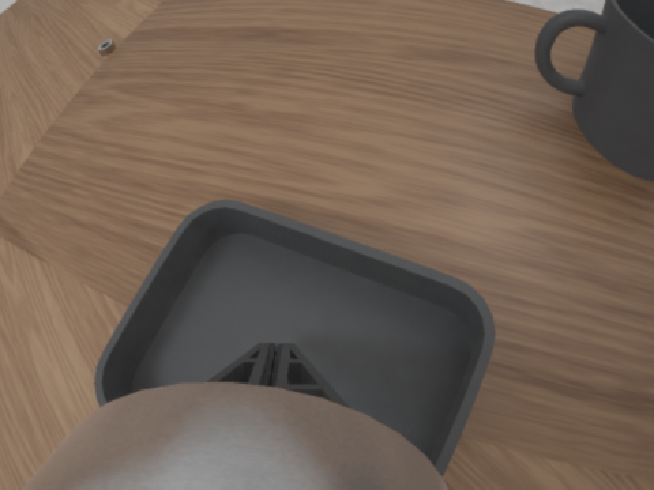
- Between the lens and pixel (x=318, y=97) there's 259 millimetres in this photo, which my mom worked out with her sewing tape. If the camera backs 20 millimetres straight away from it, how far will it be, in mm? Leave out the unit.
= 279
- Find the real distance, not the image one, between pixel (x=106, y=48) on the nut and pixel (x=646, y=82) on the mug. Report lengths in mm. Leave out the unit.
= 432
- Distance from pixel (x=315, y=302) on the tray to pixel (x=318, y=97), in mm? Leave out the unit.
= 141
